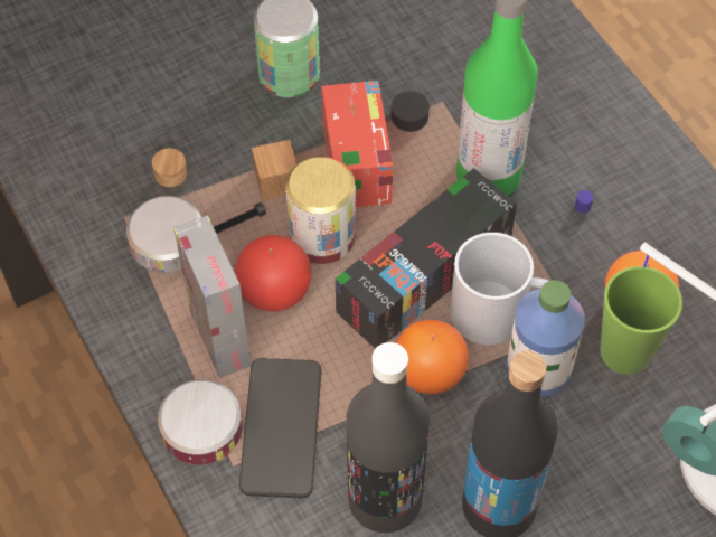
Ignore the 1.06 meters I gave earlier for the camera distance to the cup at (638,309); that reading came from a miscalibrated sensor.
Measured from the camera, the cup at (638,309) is 1.41 meters away.
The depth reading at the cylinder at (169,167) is 1.67 meters.
